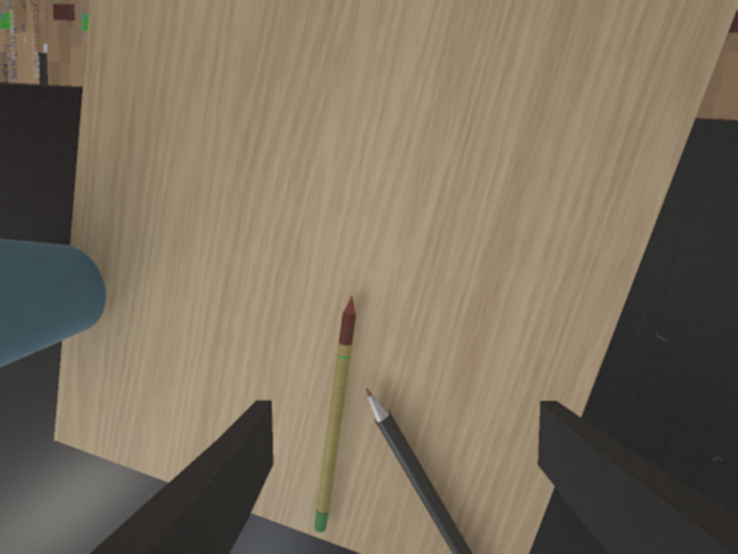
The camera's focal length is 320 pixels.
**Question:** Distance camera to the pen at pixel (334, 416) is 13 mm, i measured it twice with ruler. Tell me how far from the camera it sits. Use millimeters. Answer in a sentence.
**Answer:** Roughly 178 mm. The 13 mm figure must have the wrong number or unit.

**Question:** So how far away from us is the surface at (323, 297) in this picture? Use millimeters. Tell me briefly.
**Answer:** 178 mm.

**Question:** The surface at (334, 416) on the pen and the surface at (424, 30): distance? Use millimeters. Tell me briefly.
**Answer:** Estimated: 204 mm.

